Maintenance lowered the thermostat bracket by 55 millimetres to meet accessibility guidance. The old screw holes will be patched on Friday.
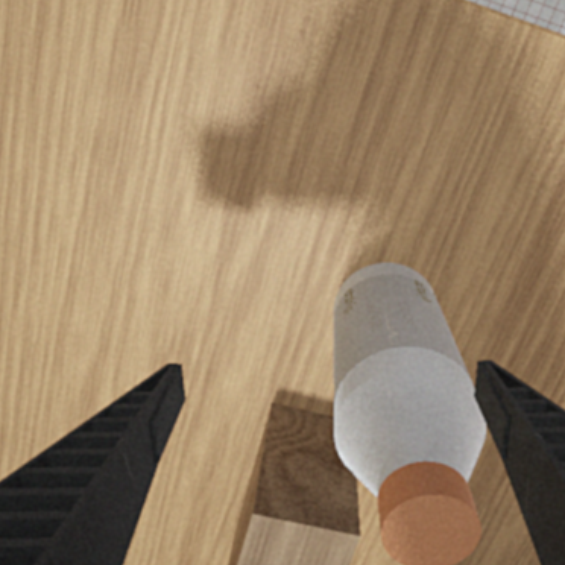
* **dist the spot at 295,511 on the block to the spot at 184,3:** 240 millimetres
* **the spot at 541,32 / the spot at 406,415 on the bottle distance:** 183 millimetres
